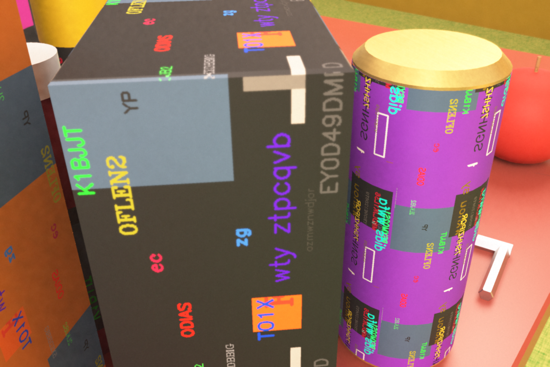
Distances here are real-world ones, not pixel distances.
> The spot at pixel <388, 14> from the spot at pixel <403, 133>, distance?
Around 401.8 cm.
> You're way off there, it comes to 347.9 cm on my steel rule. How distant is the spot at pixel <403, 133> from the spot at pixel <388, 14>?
347.9 cm.
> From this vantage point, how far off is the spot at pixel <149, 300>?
Around 11.6 cm.
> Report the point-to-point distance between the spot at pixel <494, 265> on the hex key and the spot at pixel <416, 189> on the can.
Around 10.9 cm.
